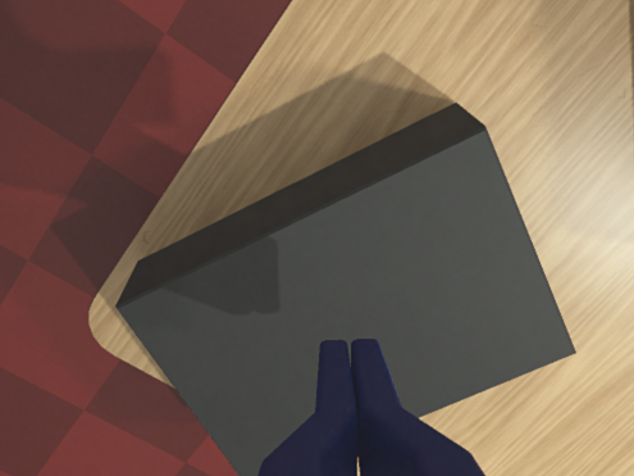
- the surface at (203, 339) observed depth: 0.191 m
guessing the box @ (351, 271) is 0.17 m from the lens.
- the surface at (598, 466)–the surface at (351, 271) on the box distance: 0.158 m
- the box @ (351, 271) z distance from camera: 0.184 m
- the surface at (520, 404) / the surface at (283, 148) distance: 0.14 m
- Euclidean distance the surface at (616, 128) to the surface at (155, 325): 0.16 m
